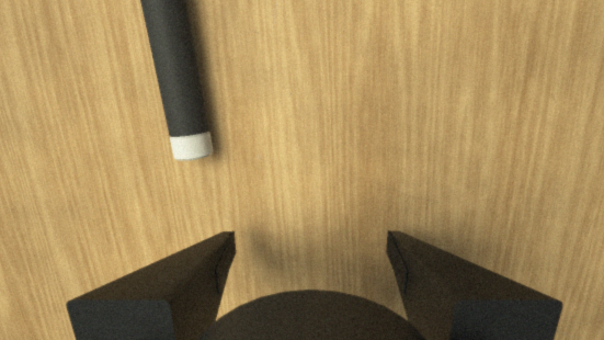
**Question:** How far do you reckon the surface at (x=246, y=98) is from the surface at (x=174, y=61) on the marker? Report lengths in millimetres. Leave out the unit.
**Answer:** 32

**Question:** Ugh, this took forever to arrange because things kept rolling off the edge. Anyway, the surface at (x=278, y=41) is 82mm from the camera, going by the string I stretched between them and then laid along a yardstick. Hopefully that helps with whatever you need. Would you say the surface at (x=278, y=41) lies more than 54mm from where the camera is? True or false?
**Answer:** true

